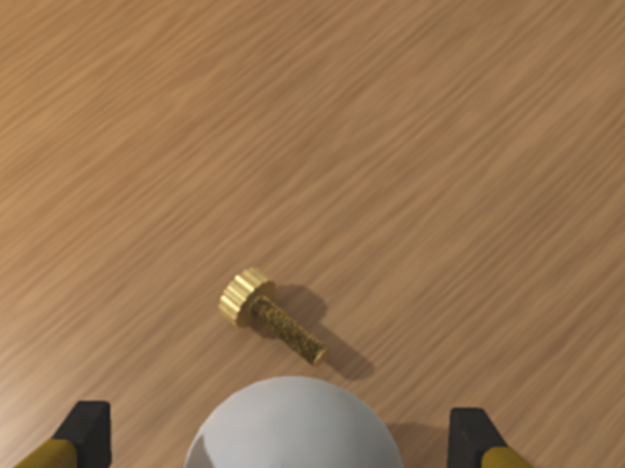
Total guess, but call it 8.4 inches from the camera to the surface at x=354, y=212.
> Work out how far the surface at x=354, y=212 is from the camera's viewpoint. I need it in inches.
9.7 inches
